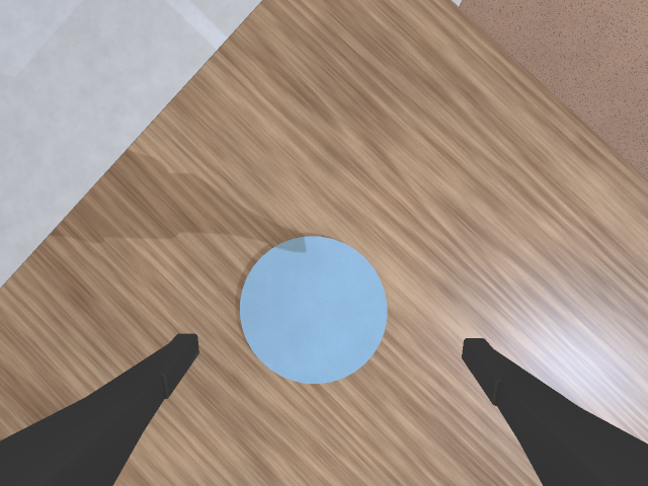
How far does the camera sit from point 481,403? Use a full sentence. The z-distance from the camera to point 481,403 is 7.4 inches.
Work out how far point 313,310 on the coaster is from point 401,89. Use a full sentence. Measured point to point, point 313,310 on the coaster and point 401,89 are 5.6 inches apart.
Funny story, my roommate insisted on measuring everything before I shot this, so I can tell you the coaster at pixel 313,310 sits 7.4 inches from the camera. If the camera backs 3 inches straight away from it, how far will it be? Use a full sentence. It works out to 10.4 inches.
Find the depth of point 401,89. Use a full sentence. The distance from the camera to point 401,89 is 7.4 inches.
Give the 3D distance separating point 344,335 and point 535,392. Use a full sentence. Measured in 3D, the distance from point 344,335 to point 535,392 is 4.5 inches.
